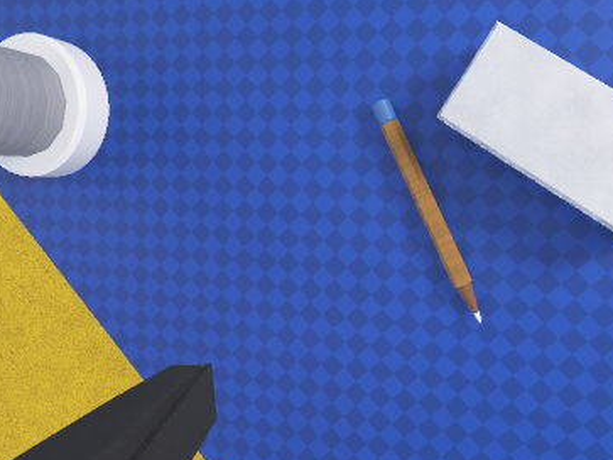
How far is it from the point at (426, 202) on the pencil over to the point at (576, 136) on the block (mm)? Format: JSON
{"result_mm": 83}
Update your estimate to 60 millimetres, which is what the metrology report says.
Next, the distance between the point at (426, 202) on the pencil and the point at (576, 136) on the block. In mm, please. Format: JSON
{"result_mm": 60}
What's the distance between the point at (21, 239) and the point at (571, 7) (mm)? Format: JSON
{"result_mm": 977}
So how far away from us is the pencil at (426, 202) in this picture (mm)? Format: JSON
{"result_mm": 186}
